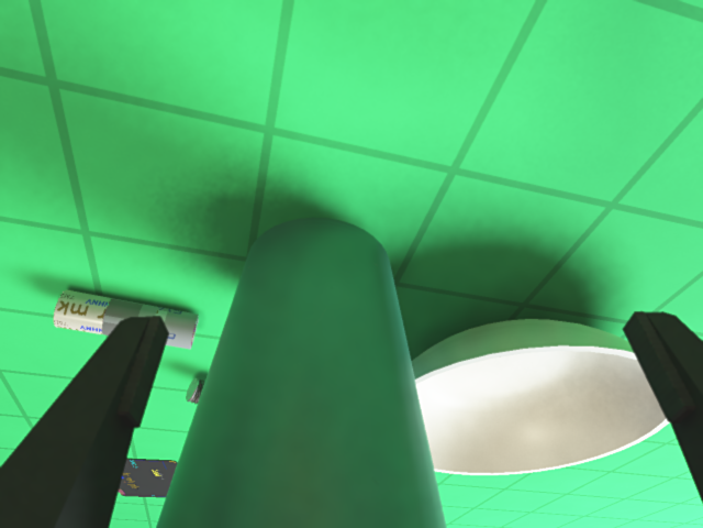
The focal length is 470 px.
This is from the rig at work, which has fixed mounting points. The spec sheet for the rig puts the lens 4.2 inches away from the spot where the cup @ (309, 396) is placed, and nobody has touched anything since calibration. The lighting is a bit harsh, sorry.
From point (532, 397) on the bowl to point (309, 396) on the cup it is 6.8 inches.
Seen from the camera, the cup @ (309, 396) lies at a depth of 4.2 inches.
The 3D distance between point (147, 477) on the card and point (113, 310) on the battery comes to 8.9 inches.
